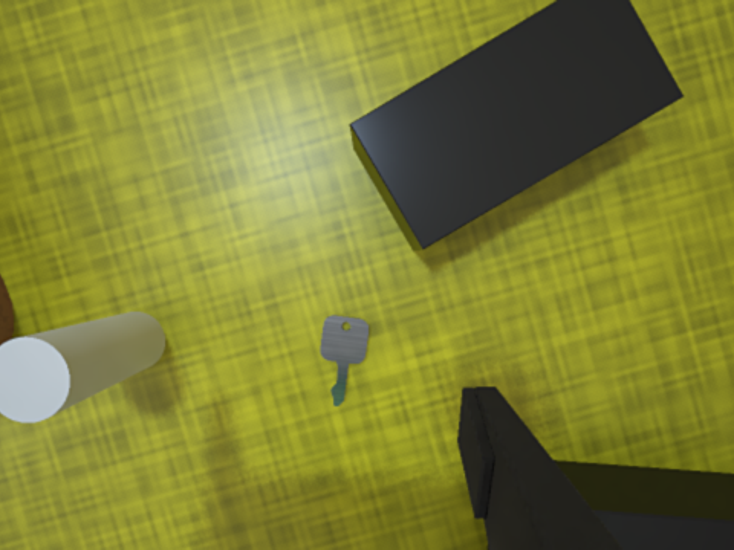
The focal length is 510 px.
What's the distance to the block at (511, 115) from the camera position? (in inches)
approximately 7.2 inches
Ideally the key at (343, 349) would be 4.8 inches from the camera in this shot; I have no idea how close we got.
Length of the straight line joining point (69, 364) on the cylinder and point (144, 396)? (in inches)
approximately 3.1 inches
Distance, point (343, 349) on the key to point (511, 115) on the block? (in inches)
approximately 4.7 inches
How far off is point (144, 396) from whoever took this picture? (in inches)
approximately 9.1 inches
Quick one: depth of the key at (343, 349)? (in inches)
approximately 8.9 inches
